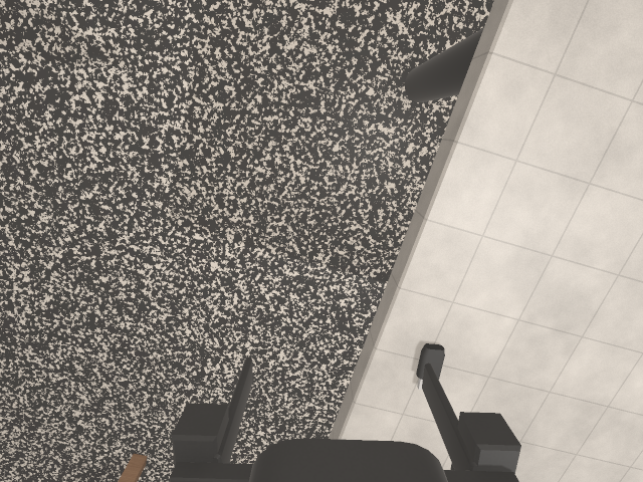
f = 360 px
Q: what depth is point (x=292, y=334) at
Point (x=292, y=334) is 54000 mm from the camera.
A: I think there's been a mix-up: it looks like 1181 mm, not 54000 mm.
